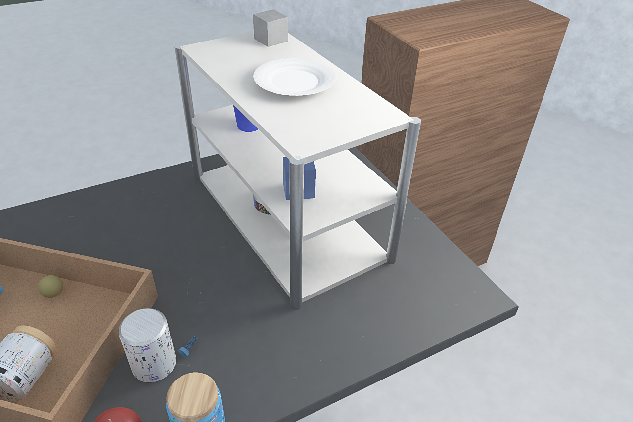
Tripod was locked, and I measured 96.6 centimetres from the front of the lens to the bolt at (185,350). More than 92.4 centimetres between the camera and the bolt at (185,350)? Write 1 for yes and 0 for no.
1
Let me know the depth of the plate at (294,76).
105.1 centimetres
